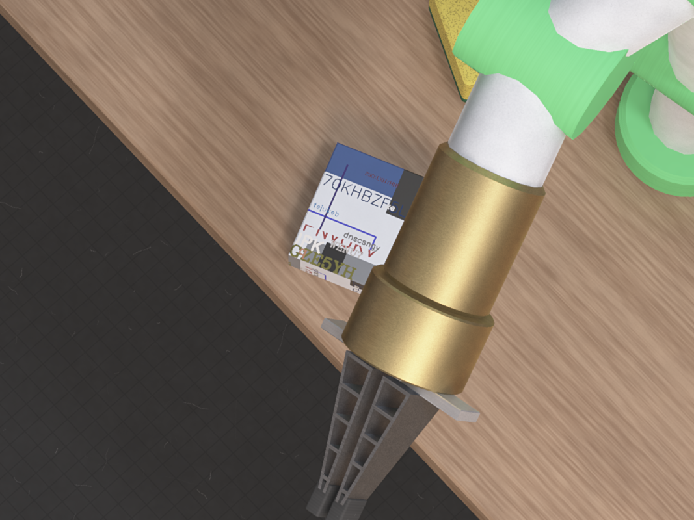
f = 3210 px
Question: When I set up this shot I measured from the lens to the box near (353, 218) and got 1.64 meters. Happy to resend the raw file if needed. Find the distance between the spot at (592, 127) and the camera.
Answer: 1.68 meters from the camera.

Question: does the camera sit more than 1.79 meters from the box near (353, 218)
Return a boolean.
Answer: False

